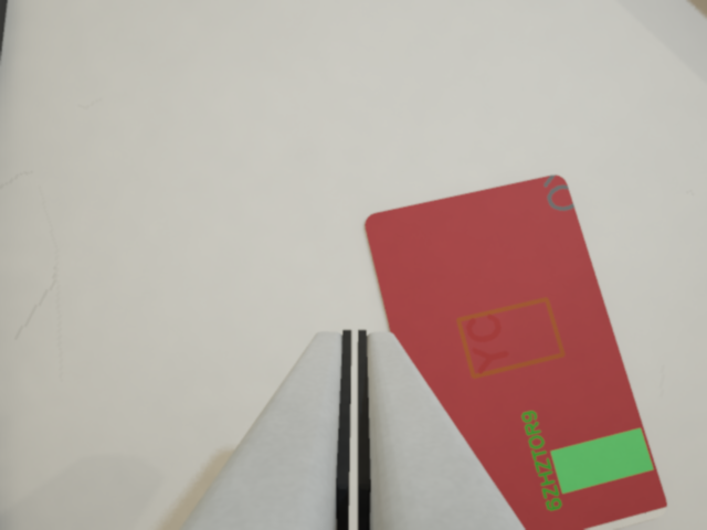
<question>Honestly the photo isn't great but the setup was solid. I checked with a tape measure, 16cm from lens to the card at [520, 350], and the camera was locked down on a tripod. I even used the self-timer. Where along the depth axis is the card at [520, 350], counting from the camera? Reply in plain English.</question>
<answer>It's 16cm.</answer>
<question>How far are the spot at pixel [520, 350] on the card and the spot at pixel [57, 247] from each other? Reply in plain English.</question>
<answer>It comes to 13.4cm.</answer>
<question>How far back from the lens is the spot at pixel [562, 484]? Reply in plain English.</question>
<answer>15.4cm from the camera.</answer>
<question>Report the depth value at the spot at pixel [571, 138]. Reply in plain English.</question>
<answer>It's 17.4cm away.</answer>
